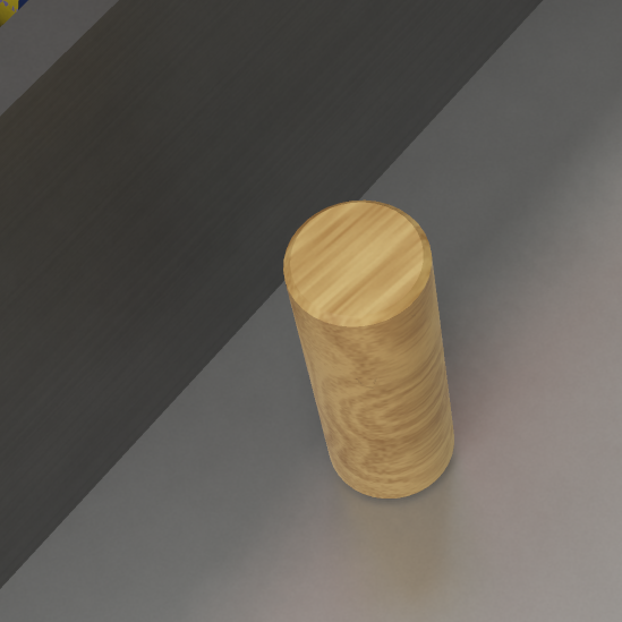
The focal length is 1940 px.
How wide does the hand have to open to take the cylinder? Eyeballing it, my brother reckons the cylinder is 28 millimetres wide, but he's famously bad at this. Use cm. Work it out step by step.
Distance ~ 37.9 cm
Edges: (306, 363), (440, 336)
Apparent size = sqrt((440 - 306)**2 + (363 - 336)**2) = 137 px
Real size = distance * apparent size / focal length = 37.9 * 137 / 1940 = 2.7 cm
